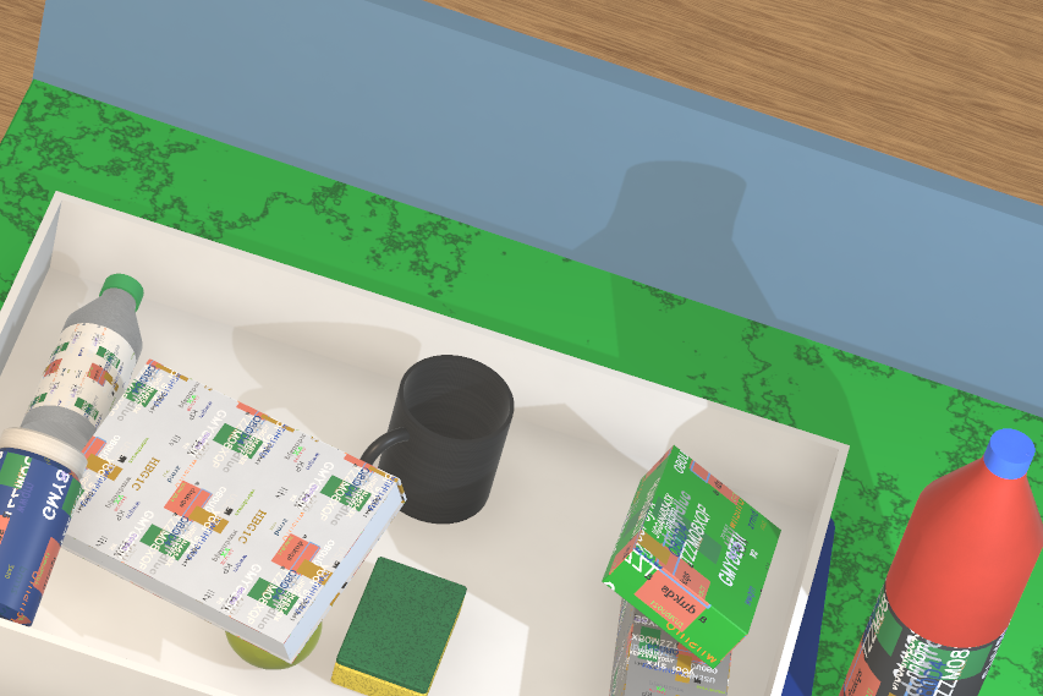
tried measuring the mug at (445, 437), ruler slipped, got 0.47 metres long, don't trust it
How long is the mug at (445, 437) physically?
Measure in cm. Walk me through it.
Depth ≈ 335.7 cm
Edges: (406, 513), (483, 364)
Apparent span = sqrt((483 - 406)^2 + (513 - 364)^2) = 168 px
Focal length ≈ 4730 px
Actual span = depth * apparent span / focal length = 335.7 * 168 / 4730 = 11.9 cm
